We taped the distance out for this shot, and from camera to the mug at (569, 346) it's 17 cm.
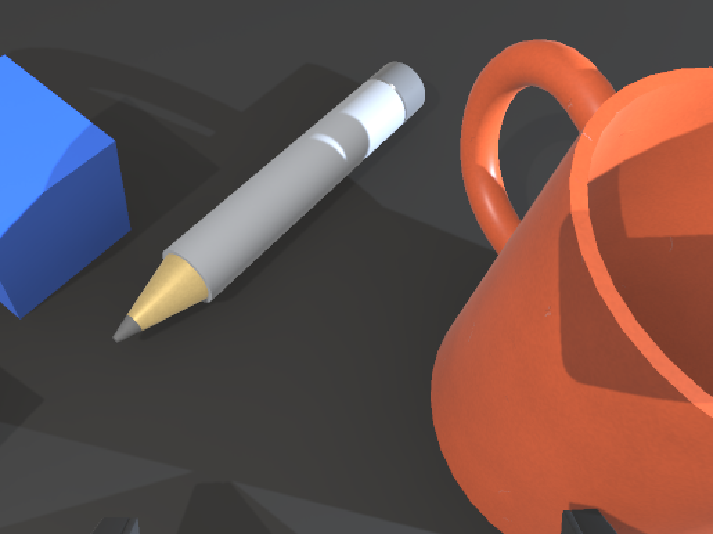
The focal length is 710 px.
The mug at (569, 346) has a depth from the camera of 17 cm.
